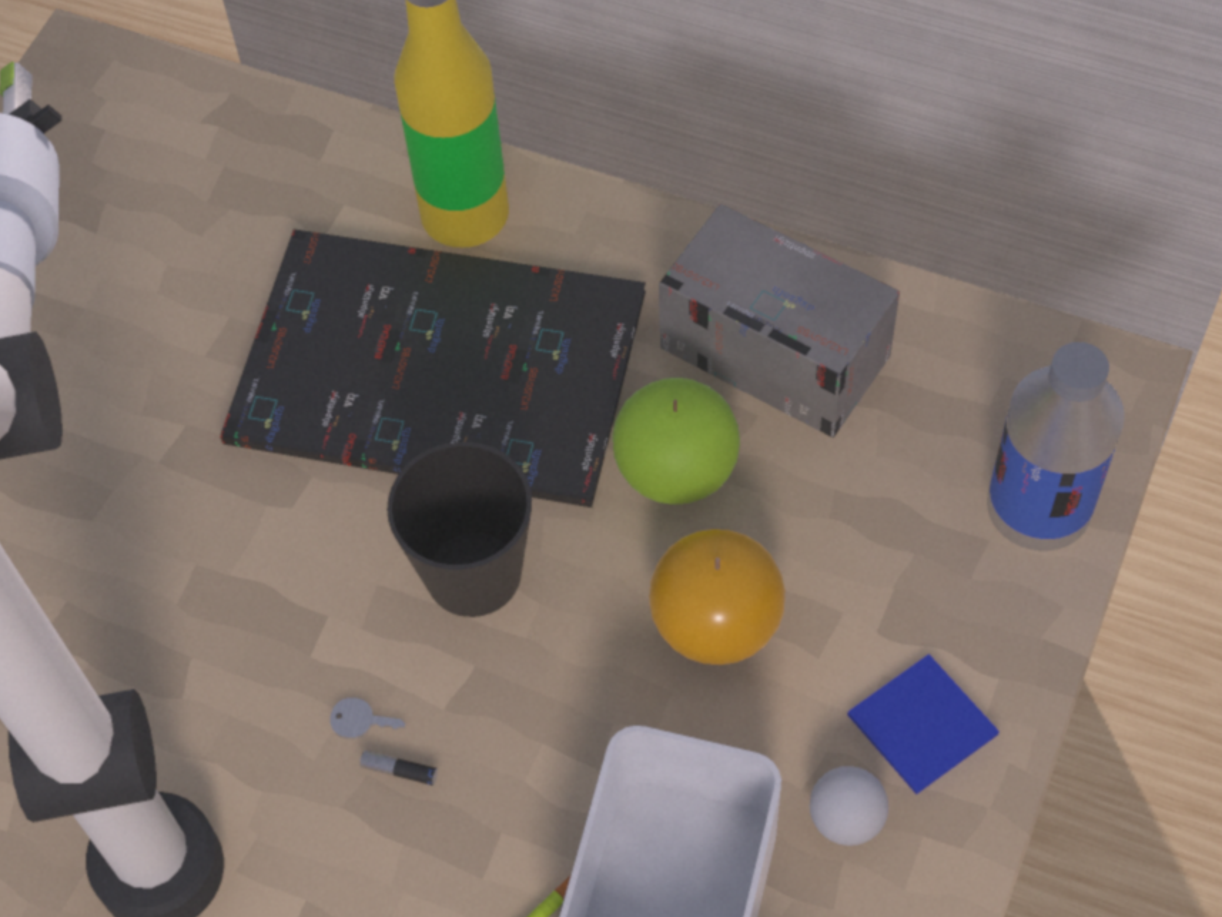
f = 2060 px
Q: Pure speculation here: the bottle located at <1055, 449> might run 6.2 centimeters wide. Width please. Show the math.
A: Depth ≈ 114.6 cm
Edge pixels: (1004, 428), (1110, 463)
Apparent size = √((1110 - 1004)² + (463 - 428)²) = 112 px
Physical size = depth · apparent size / focal length = 114.6 · 112 / 2060 = 6.2 cm
